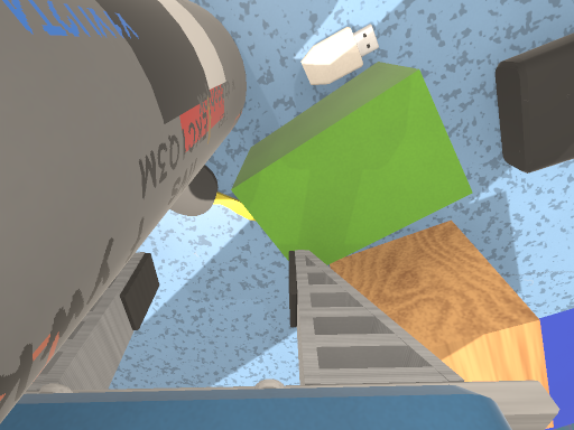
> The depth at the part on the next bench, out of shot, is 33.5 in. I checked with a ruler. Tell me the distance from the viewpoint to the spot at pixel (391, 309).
4.7 in
